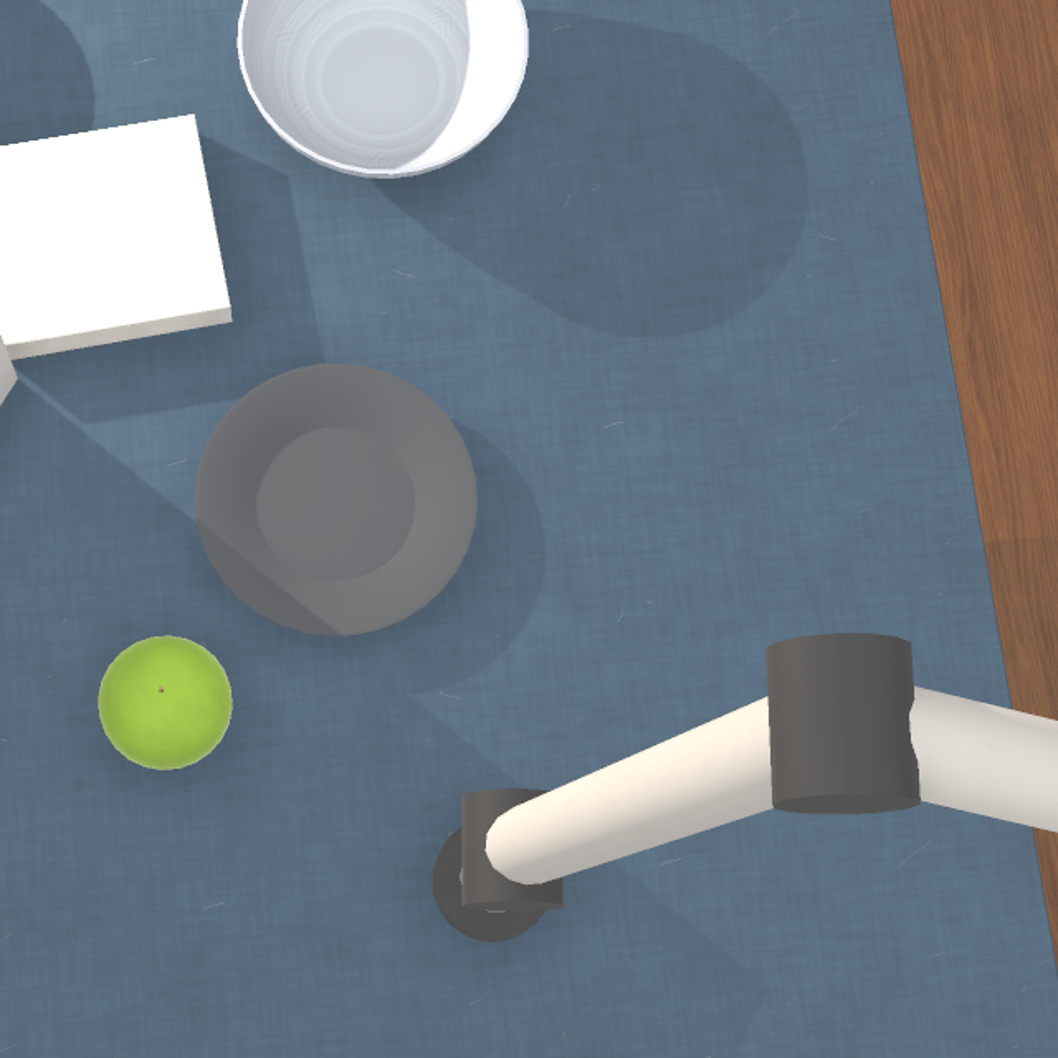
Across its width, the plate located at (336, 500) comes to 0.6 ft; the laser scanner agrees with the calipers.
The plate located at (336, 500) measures 0.6 ft across.
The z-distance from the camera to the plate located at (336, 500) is 5 ft.
